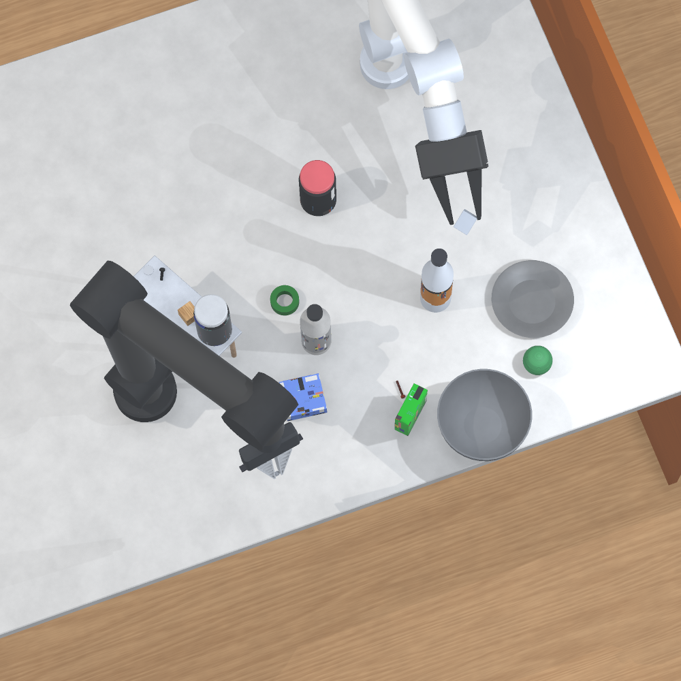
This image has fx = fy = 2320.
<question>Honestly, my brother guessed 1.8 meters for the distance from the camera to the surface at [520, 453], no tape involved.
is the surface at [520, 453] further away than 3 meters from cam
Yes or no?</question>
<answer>Yes.</answer>
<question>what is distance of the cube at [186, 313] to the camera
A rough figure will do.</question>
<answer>4.3 meters.</answer>
